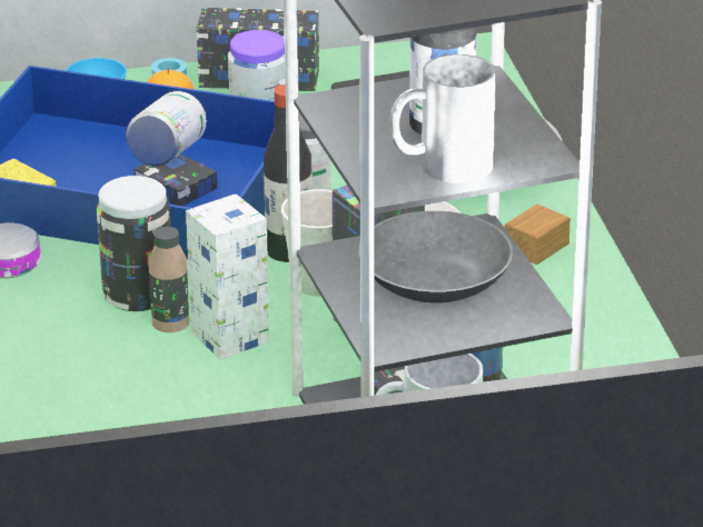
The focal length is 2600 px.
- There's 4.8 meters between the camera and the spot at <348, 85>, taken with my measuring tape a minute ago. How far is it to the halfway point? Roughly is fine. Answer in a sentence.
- That would be 2.4 meters.
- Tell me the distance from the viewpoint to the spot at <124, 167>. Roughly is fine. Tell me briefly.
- 4.6 meters from the camera.
